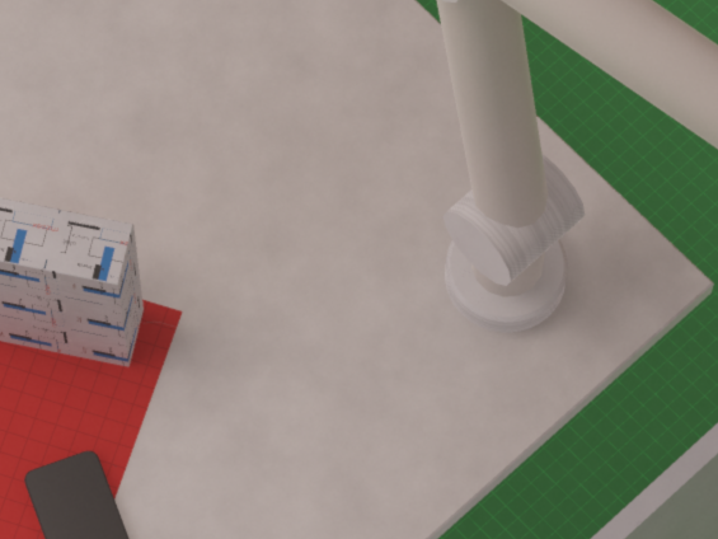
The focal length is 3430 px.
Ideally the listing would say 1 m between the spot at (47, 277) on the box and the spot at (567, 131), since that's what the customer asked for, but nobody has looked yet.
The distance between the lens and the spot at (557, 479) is 3.9 m.
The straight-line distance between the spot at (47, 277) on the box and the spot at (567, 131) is 1.1 m.
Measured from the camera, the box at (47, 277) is 3.1 m away.
